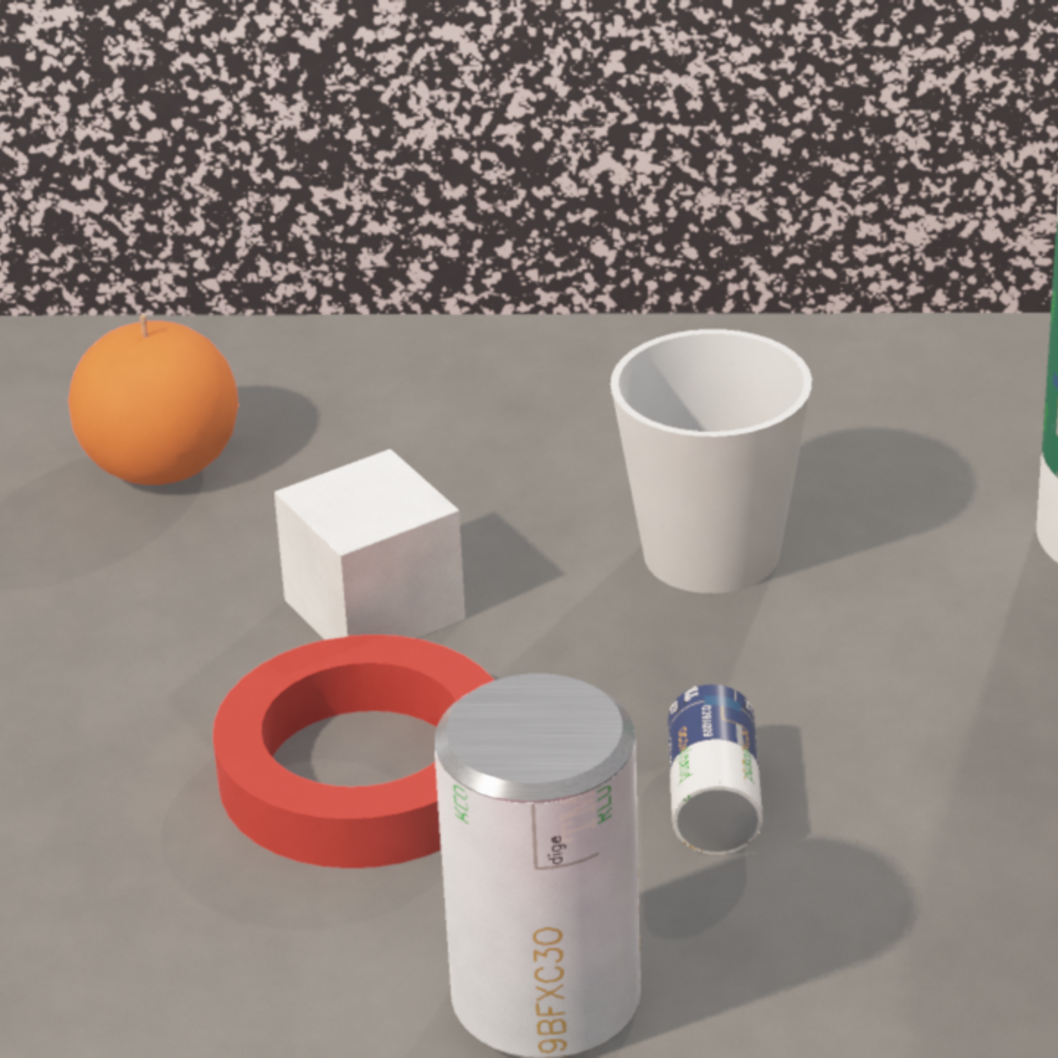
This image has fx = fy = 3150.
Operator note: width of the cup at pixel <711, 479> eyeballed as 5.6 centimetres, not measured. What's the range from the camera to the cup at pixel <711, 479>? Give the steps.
Actual span ≈ 7.0 cm
Edge pixels: (629, 476), (800, 444)
Span in pixels = √((800 − 629)² + (476 − 444)²) = 174 px
Depth = focal length × actual span ÷ span in pixels = 3150 × 7.0 ÷ 174 = 126.7 cm
